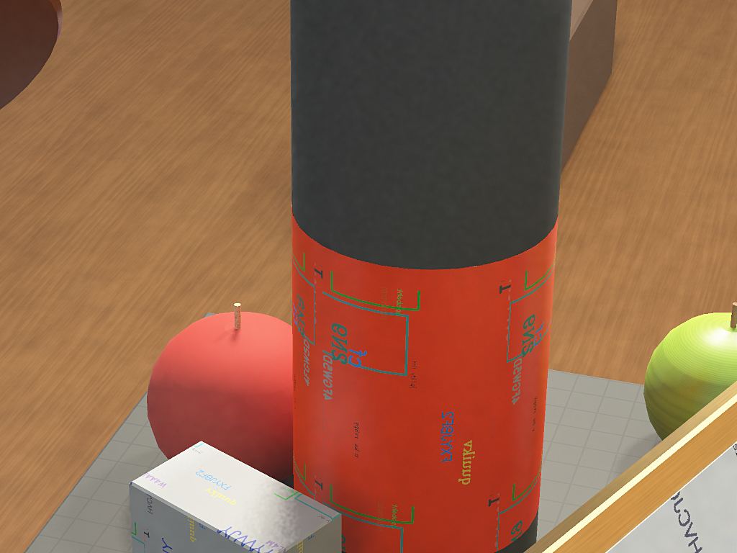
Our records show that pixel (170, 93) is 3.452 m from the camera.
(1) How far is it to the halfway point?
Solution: 1.726 m
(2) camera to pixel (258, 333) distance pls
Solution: 0.864 m
